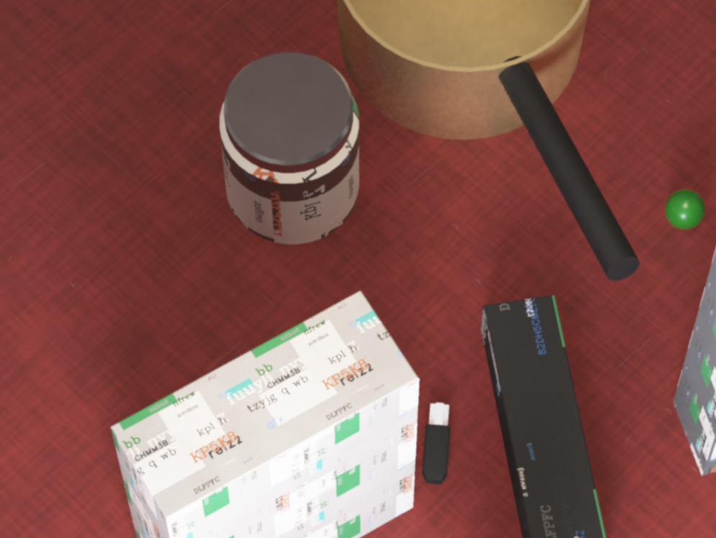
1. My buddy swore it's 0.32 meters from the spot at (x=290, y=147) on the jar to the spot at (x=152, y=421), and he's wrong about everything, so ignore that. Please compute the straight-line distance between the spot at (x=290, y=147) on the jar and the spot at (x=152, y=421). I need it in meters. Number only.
0.25
